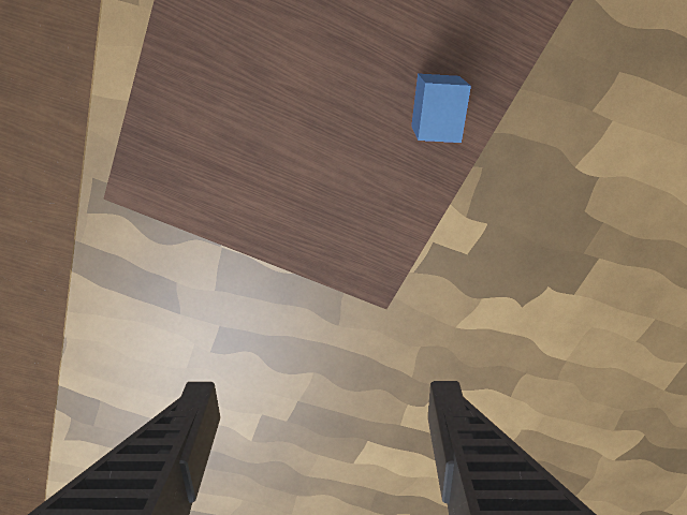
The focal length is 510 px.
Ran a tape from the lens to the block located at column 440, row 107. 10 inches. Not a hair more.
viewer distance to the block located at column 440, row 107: 10 inches.
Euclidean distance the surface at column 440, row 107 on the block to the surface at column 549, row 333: 7 inches.
